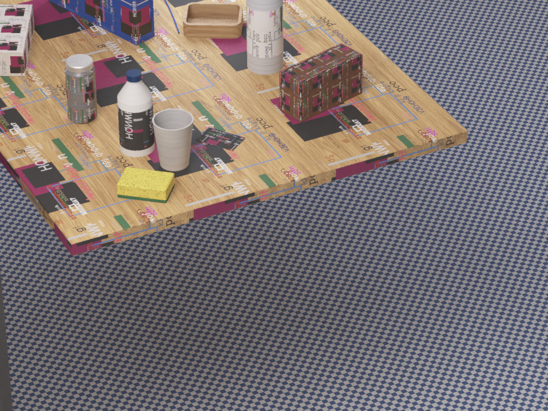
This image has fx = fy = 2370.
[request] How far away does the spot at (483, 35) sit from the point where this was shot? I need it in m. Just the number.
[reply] 6.7
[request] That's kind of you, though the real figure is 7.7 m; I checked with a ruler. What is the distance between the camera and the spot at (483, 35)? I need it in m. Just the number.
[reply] 7.7
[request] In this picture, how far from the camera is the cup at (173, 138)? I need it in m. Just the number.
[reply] 5.3
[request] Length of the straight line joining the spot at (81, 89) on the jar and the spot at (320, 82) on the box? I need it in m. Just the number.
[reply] 0.6
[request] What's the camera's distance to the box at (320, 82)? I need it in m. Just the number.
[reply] 5.5
